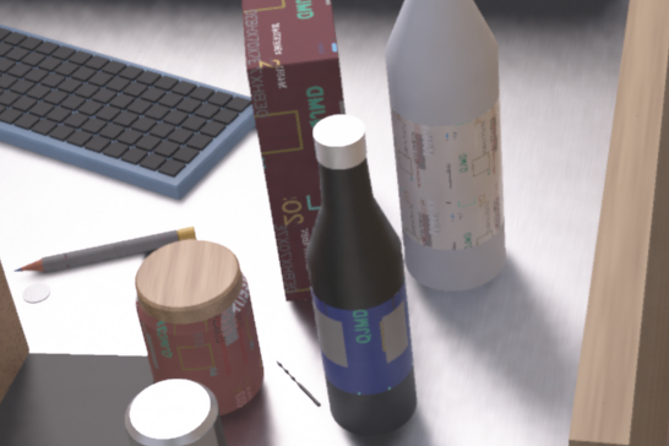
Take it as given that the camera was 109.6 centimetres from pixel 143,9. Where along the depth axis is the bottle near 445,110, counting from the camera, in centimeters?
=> 76.2 centimetres
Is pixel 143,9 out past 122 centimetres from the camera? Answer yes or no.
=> no
